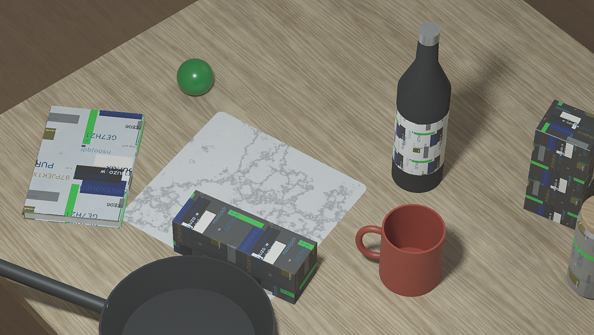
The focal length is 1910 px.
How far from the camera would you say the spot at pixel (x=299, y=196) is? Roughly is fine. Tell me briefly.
About 2.8 m from the camera.
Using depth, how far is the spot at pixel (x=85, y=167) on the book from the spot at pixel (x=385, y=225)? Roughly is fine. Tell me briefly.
I get 0.5 m.
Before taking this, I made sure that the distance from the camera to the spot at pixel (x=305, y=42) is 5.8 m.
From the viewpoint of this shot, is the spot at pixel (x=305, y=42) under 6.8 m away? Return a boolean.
True
